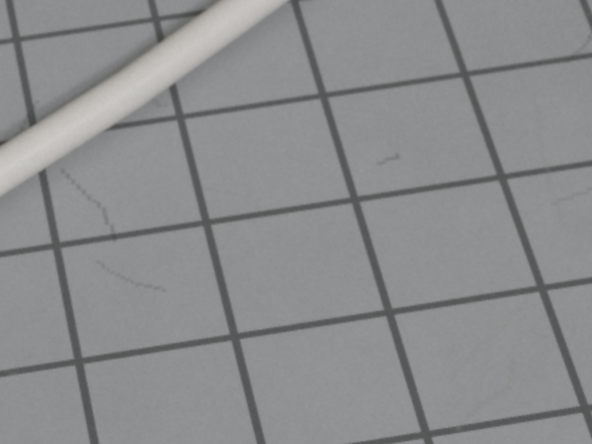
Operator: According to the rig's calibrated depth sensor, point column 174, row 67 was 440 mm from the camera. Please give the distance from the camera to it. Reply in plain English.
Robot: That's given as 440 mm.
